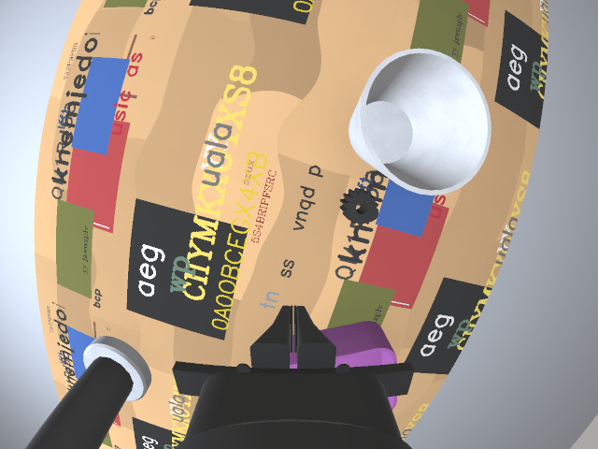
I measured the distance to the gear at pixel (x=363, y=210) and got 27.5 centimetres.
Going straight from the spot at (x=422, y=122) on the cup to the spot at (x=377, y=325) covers 21.8 centimetres.
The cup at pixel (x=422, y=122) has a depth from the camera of 24.8 centimetres.
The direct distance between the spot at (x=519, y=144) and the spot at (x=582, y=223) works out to 203.7 centimetres.
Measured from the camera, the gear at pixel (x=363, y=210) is 27.5 centimetres away.
